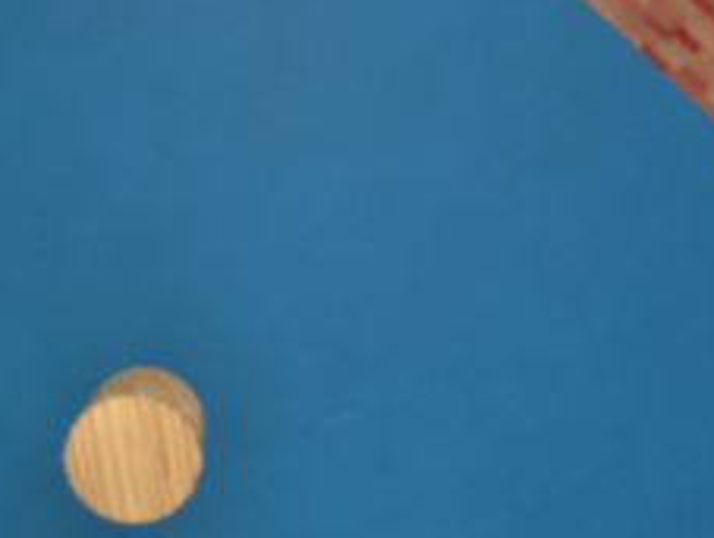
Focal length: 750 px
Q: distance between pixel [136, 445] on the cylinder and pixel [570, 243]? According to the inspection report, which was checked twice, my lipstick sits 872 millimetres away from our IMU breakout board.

Approximately 174 millimetres.

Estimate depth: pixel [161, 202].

Approximately 269 millimetres.

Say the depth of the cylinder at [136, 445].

Approximately 232 millimetres.

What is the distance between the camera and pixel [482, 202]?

Approximately 289 millimetres.

